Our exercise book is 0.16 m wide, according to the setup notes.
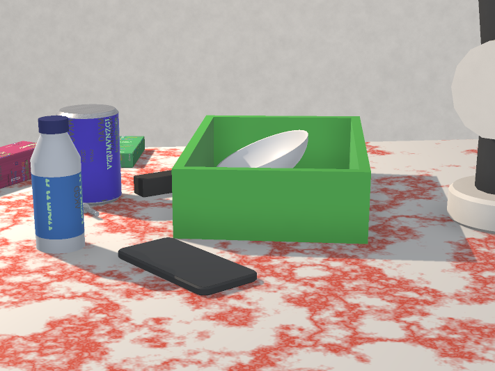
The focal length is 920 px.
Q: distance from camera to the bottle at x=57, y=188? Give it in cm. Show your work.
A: True size ~ 13.8 cm
Edges: (52, 115), (61, 253)
Size in pixels = sqrt((61 - 52)**2 + (253 - 115)**2) = 138 px
Depth = focal length * true size / size in pixels = 920 * 13.8 / 138 = 92.0 cm
